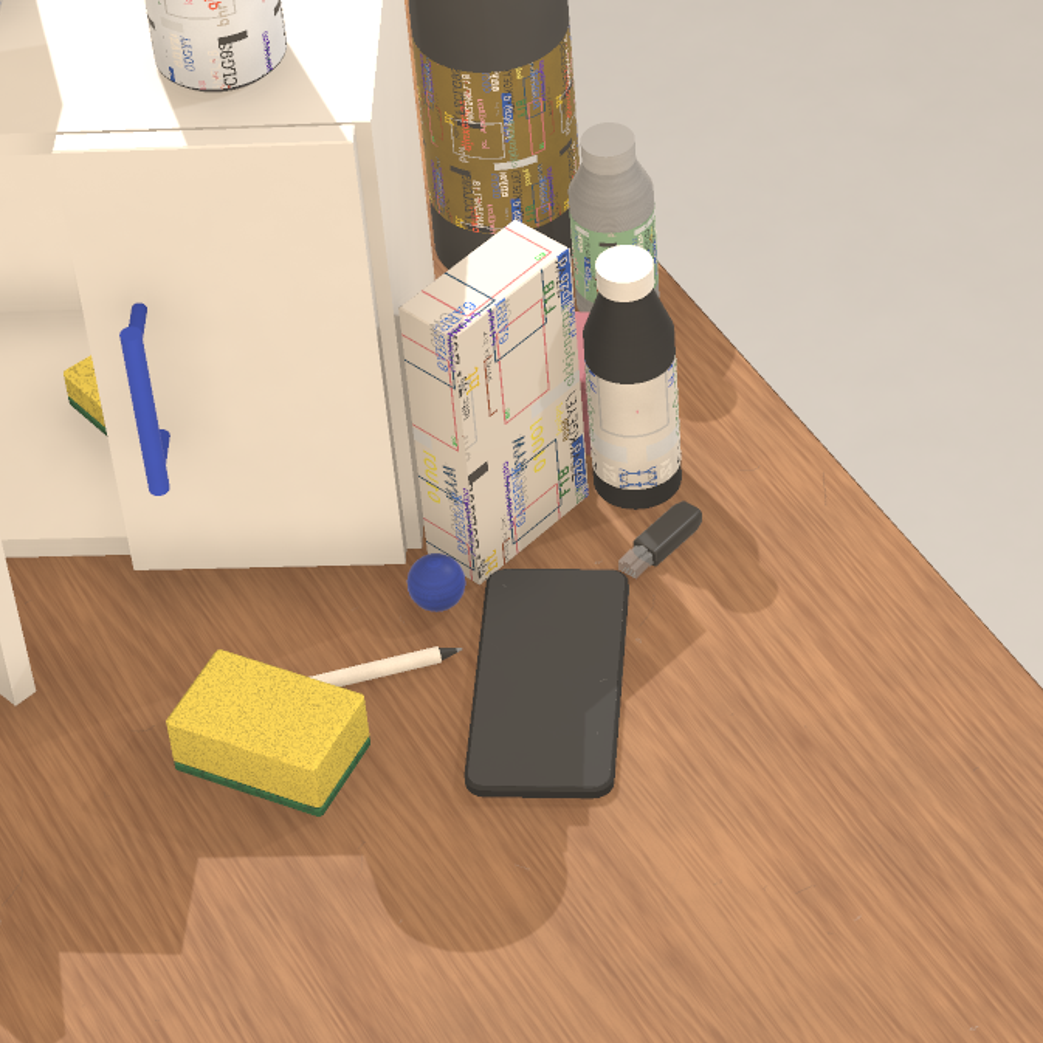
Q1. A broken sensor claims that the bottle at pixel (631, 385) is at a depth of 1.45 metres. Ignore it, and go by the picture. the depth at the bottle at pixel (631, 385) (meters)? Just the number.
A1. 1.98

